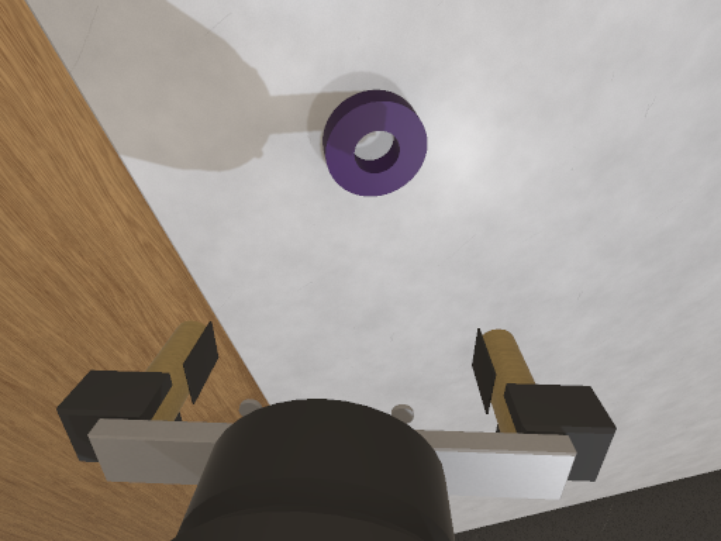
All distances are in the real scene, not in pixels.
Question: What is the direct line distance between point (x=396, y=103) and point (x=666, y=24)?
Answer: 192 millimeters

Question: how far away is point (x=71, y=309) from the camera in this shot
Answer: 1287 millimeters

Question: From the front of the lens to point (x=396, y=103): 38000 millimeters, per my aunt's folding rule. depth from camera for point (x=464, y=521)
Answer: 1104 millimeters

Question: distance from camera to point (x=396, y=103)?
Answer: It looks closer to 267 millimeters, so I'd double-check that 38000 millimeters.

